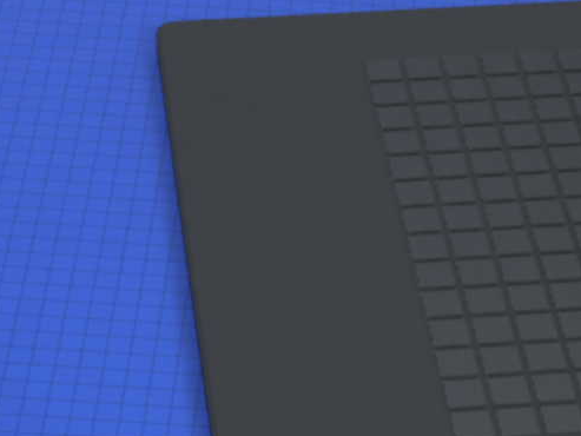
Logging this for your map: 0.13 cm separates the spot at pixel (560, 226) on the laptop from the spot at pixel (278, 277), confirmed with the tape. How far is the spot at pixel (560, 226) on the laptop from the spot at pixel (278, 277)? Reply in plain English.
0.13 cm can't be right. It looks like about 0.132 m.
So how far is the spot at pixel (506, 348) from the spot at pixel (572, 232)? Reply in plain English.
Just about 0.086 m.
